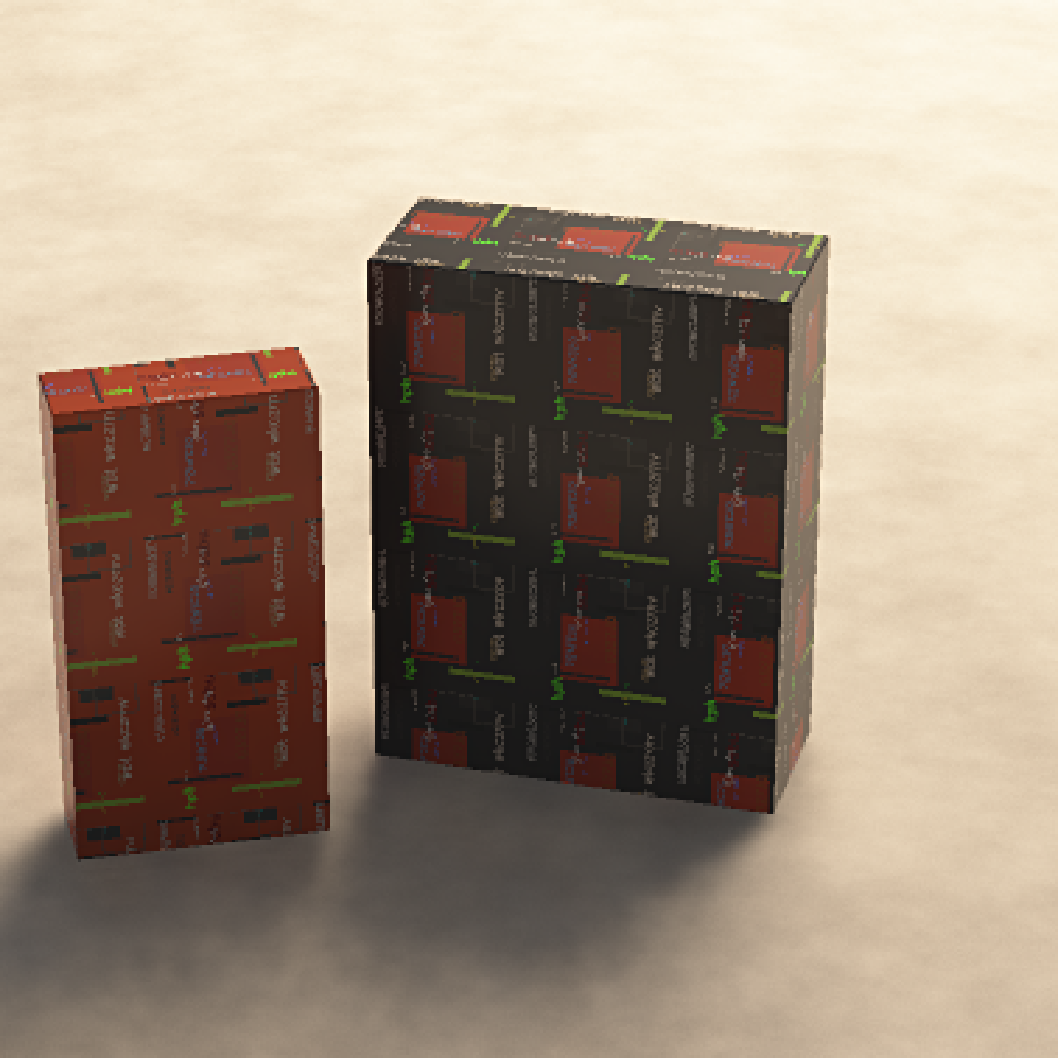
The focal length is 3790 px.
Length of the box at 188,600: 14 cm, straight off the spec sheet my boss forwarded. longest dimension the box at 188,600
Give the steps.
Physical span ≈ 14.0 cm (from the question)
No estimate is needed, so the answer is 14.0 cm.
